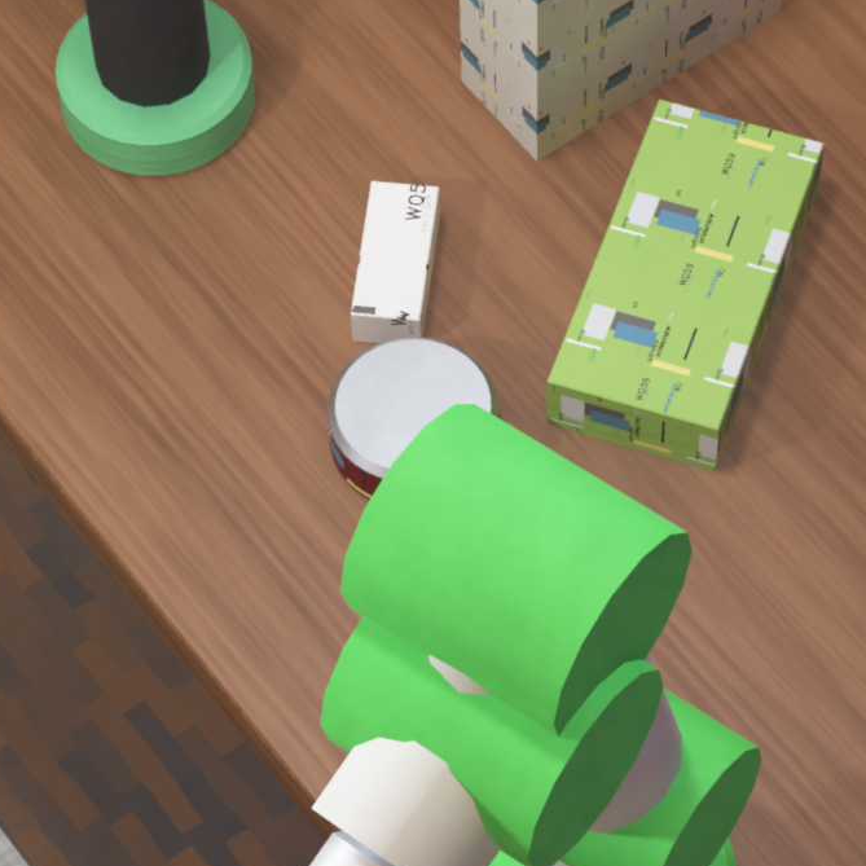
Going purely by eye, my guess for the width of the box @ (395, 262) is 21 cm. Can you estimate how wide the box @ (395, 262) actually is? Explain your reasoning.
Distance ~ 192.7 cm
Edges: (360, 258), (432, 268)
Apparent span = sqrt((432 - 360)**2 + (268 - 258)**2) = 73 px
Focal length ~ 3800 px
Real span = distance * apparent span / focal length = 192.7 * 73 / 3800 = 3.7 cm
